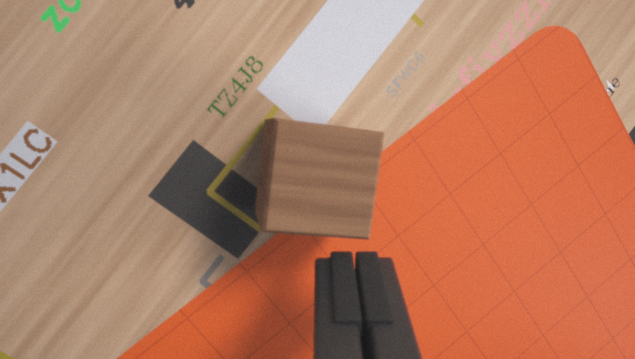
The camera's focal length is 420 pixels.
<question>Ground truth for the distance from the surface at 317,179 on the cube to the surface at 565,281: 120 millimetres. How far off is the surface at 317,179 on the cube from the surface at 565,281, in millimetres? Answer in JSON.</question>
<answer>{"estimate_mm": 120}</answer>
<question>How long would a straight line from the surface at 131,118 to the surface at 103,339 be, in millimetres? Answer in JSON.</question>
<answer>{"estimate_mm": 70}</answer>
